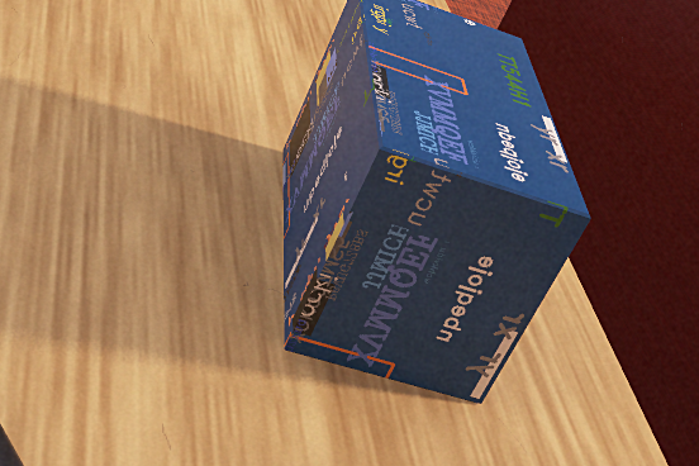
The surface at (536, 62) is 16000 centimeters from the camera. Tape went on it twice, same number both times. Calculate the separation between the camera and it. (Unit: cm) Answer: I think there's been a mix-up: it looks like 136.8 centimeters, not 16000 centimeters.
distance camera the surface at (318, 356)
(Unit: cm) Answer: 37.6 centimeters
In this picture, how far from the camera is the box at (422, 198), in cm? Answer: 34.6 centimeters
